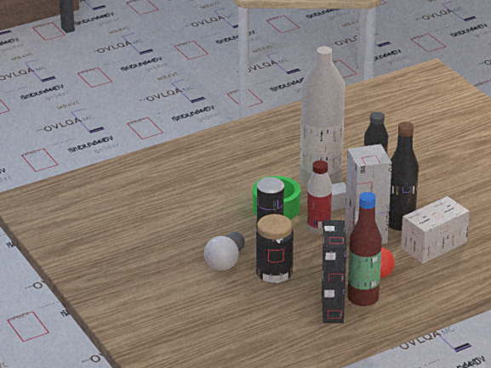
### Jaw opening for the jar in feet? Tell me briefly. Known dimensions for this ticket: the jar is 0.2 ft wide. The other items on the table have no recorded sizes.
The physical width of the jar comes out to 0.2 ft.

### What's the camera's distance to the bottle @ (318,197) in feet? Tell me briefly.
Measured from the camera, the bottle @ (318,197) is 9.8 ft away.

